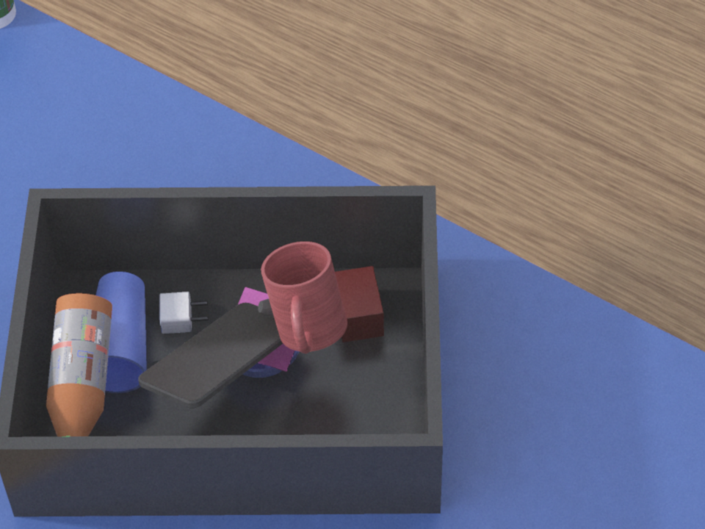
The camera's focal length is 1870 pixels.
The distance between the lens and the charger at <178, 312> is 1.9 m.
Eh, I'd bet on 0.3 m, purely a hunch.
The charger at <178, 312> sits 1.9 m from the camera.
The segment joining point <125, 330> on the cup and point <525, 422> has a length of 0.4 m.
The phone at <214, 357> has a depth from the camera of 1.8 m.
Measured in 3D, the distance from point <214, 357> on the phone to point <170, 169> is 0.3 m.
